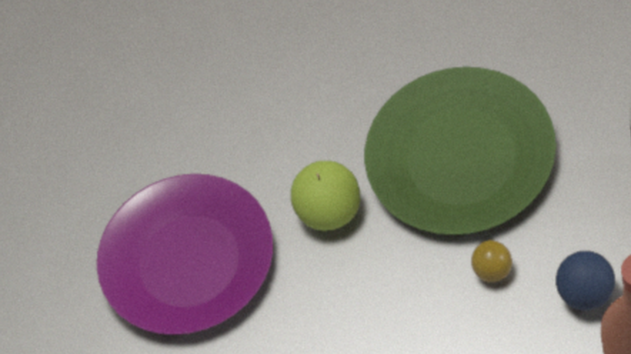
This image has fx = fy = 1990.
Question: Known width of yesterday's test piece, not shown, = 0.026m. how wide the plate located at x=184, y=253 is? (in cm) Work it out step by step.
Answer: Distance: about 194.7 cm
Edge pixels: (102, 286), (267, 220)
Size in pixels = sqrt((267 - 102)^2 + (286 - 220)^2) = 178 px
Actual size = distance * size in pixels / focal length = 194.7 * 178 / 1990 = 17.4 cm
